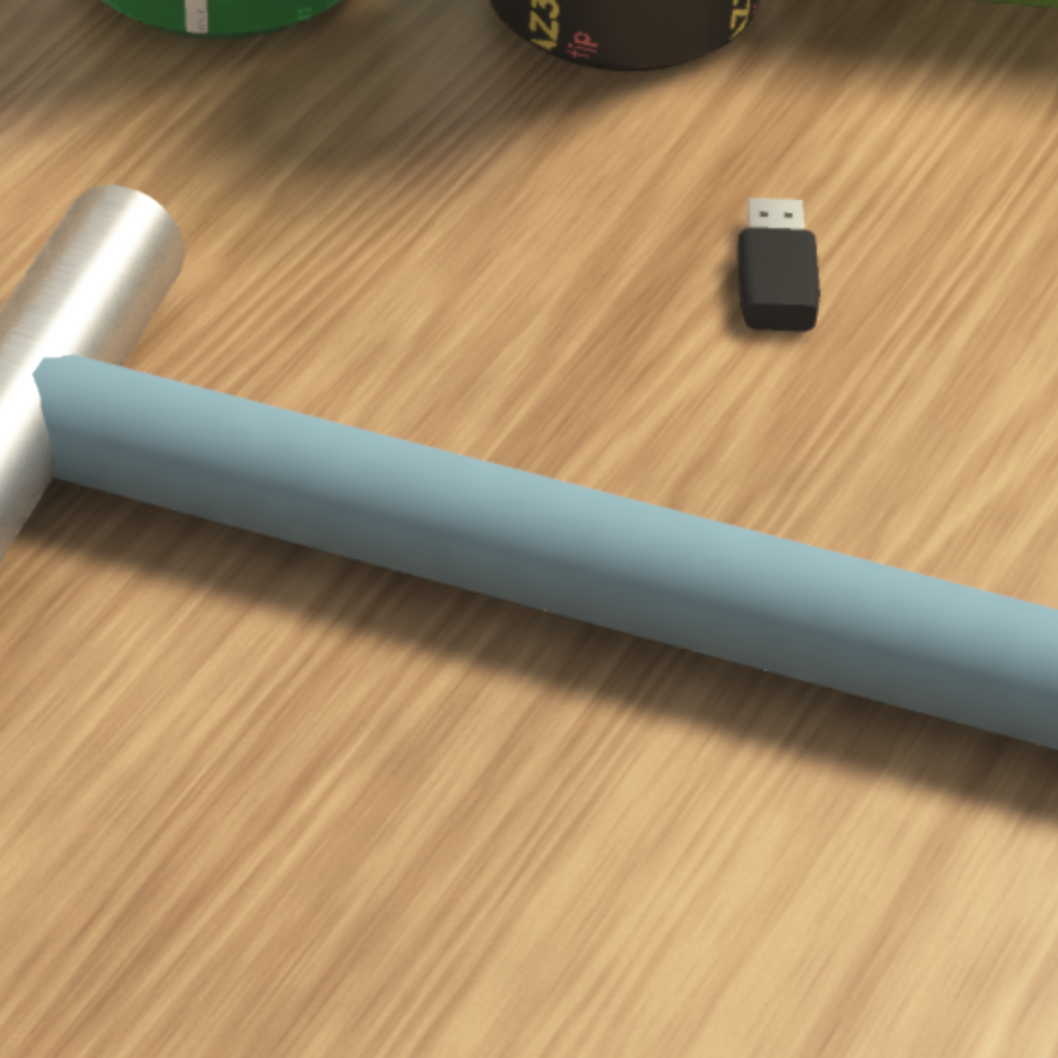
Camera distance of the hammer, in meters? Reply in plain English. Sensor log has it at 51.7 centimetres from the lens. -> That's 0.517 m.
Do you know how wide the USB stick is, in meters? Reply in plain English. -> 0.017 m wide.
